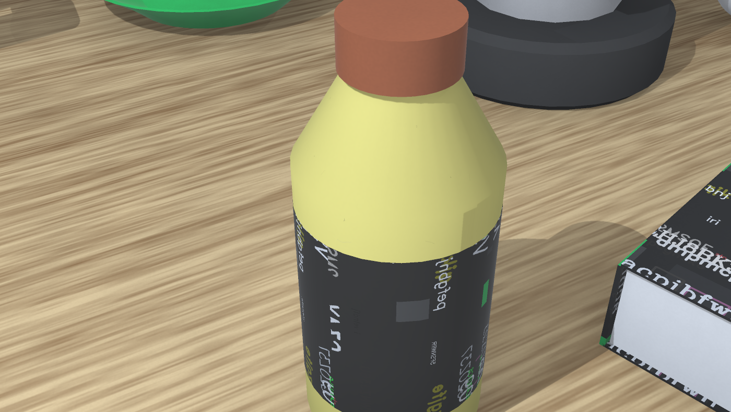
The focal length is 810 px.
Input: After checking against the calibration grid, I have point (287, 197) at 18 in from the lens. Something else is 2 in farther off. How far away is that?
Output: 20 in
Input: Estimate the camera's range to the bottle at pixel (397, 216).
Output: approximately 9.7 in
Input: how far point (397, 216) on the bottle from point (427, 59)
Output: approximately 1.9 in
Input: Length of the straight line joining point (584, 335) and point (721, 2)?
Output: approximately 15.1 in
